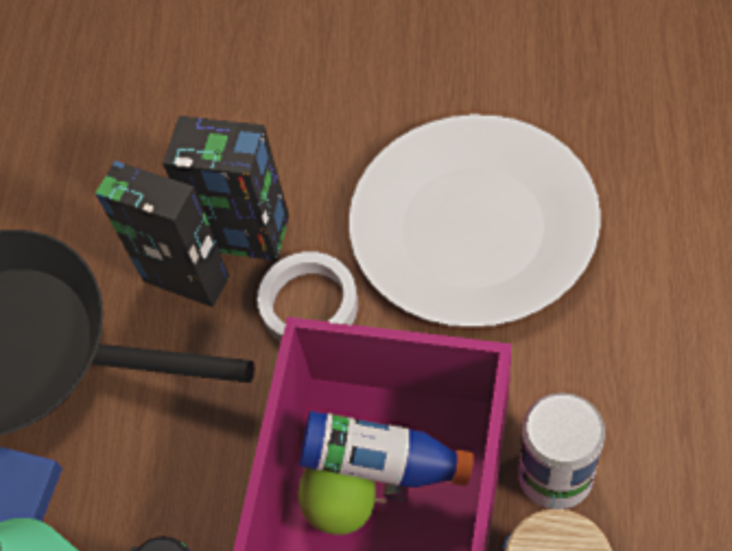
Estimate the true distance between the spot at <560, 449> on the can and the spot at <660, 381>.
around 195 mm
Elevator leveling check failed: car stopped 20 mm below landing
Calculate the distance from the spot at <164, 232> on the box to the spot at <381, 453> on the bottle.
around 291 mm
